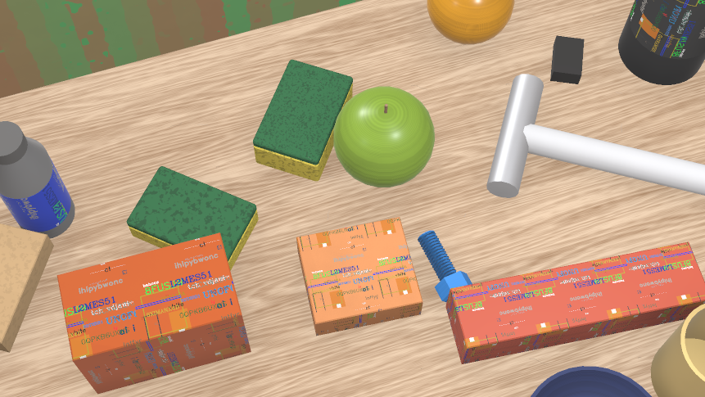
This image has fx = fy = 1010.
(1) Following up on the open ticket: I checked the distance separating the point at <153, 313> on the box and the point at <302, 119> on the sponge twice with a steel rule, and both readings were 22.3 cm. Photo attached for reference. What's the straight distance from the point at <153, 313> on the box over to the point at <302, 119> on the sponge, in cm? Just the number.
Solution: 22.3
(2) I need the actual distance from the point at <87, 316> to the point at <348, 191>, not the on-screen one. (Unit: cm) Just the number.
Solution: 25.2
